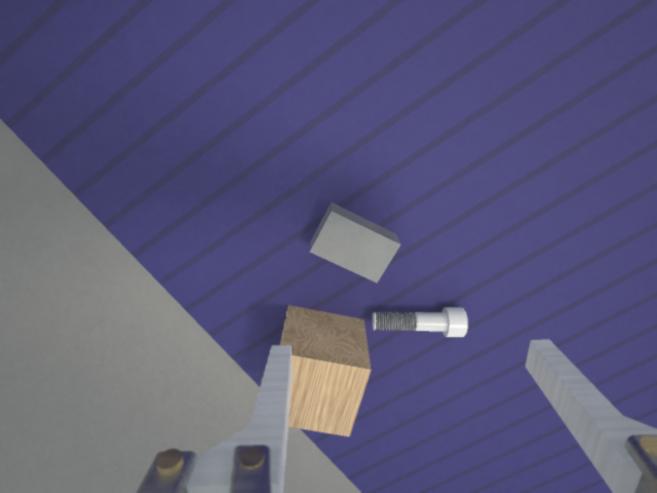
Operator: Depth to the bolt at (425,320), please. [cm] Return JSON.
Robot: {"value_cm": 23}
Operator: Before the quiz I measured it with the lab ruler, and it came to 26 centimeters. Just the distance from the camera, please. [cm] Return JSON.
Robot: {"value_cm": 26}
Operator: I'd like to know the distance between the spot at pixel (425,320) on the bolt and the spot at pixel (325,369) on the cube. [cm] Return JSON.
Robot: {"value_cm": 7}
